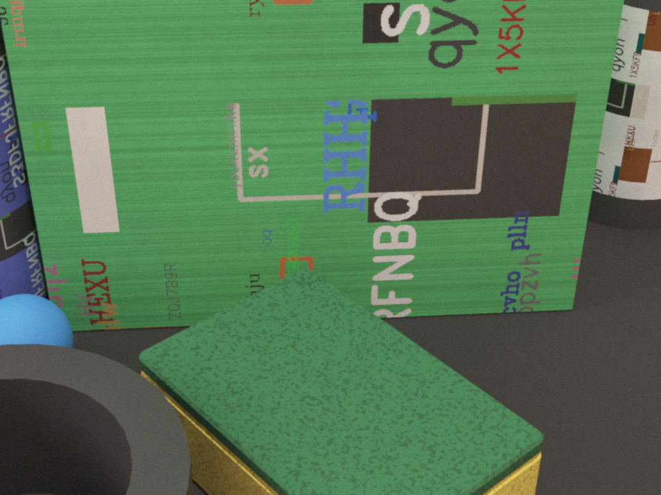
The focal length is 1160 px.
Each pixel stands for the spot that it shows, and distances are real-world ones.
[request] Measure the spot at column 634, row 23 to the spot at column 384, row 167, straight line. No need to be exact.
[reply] 12 cm
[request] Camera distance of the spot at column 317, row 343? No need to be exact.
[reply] 36 cm
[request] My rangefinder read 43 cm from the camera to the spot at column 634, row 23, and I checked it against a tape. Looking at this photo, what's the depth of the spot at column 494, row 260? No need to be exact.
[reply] 42 cm
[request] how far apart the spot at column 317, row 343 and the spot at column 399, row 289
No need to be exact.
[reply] 7 cm
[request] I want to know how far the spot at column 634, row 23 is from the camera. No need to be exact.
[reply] 43 cm
